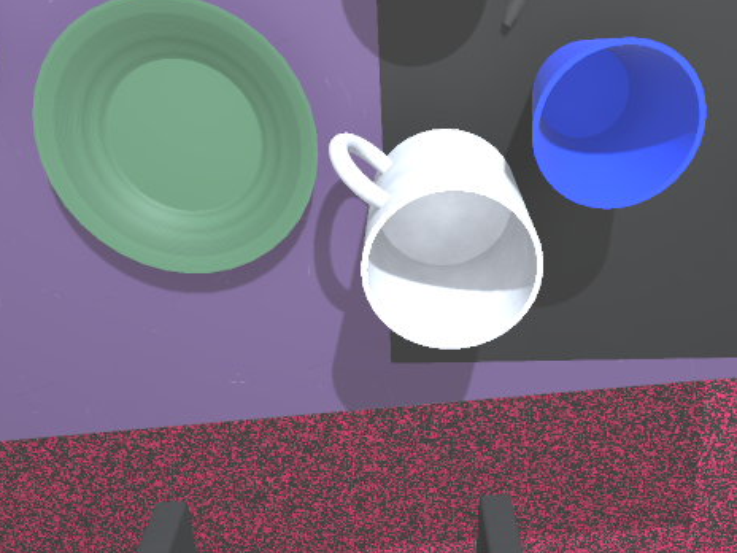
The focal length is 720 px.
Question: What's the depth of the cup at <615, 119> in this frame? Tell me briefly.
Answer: 42 centimeters, roughly.

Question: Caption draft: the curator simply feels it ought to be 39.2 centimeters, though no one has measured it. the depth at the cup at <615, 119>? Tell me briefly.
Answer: It's roughly 42 centimeters from the lens.

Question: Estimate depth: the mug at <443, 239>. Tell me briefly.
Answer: The camera is 45.9 centimeters from the mug at <443, 239>.

